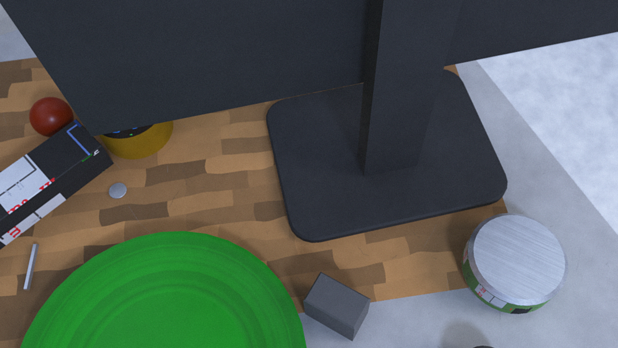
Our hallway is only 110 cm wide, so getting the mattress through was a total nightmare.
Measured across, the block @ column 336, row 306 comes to 5 cm.
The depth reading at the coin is 55.6 cm.
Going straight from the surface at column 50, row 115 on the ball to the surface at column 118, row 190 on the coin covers 10.4 cm.
